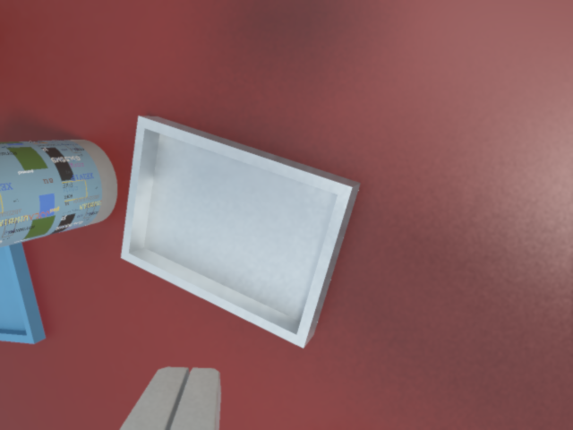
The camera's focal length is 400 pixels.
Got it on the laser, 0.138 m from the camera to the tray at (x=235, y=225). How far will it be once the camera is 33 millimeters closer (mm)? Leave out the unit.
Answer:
105
